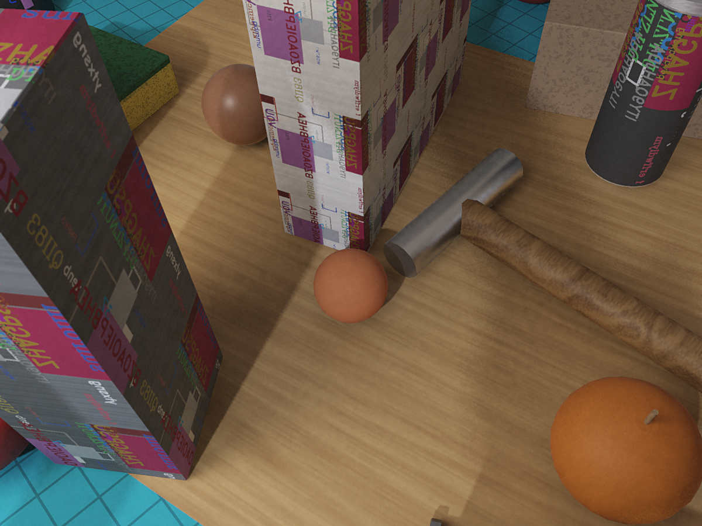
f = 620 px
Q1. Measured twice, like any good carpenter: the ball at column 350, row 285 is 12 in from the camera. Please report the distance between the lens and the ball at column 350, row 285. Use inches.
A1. 12 in

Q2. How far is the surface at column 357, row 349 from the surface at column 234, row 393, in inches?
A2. 2.6 in

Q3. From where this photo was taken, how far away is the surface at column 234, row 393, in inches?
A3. 12.2 in

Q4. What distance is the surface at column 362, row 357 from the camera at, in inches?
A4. 12.6 in

